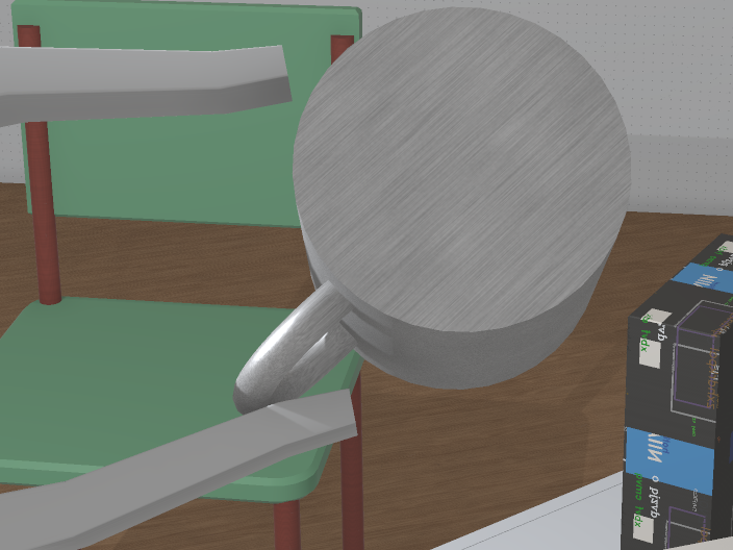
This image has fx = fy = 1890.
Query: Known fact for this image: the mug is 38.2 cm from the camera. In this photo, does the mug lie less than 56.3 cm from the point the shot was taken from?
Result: yep
